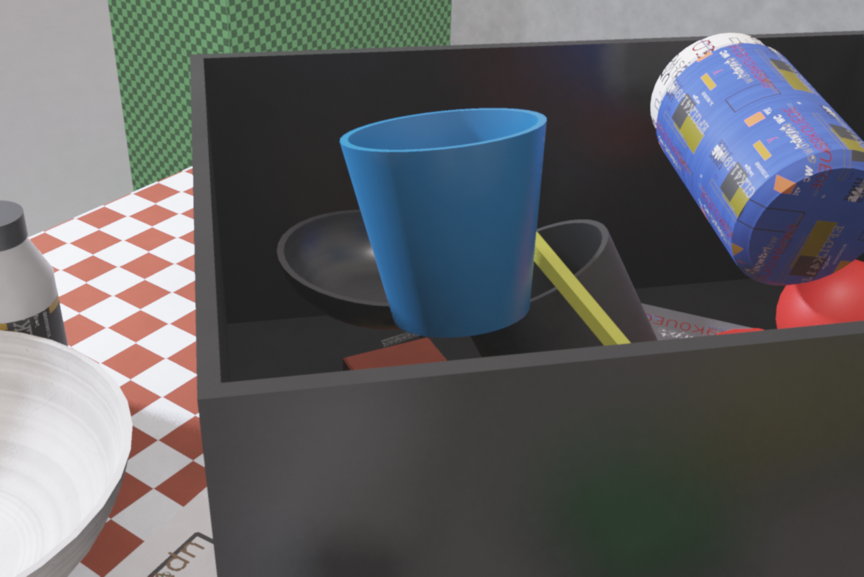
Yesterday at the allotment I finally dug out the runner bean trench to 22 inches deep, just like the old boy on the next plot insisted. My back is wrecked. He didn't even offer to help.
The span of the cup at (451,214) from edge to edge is 2.5 inches.
